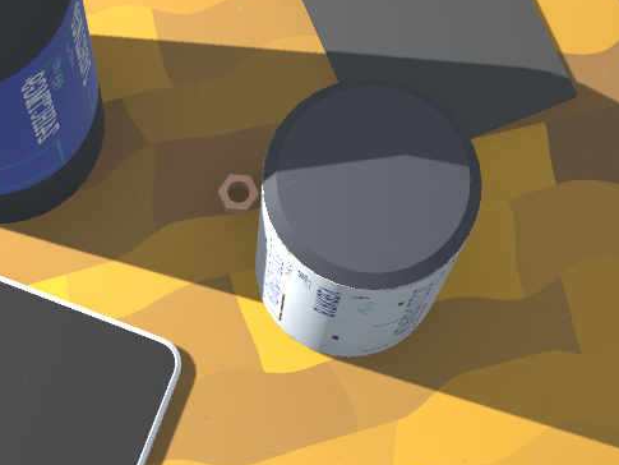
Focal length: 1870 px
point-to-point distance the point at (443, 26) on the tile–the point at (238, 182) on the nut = 3.9 inches
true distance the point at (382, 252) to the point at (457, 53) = 6.4 inches
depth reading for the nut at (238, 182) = 26.7 inches
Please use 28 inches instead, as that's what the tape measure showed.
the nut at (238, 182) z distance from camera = 28 inches
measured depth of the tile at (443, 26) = 28.9 inches
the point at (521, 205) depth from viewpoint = 28.4 inches
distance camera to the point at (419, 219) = 23 inches
